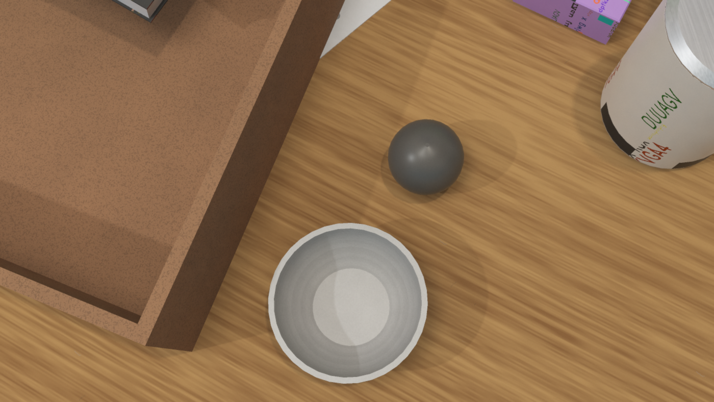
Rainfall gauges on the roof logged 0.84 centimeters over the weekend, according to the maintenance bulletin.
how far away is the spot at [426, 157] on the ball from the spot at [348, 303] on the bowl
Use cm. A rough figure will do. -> Approximately 9 centimeters.
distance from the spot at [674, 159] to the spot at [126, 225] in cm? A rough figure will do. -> Estimated: 32 centimeters.
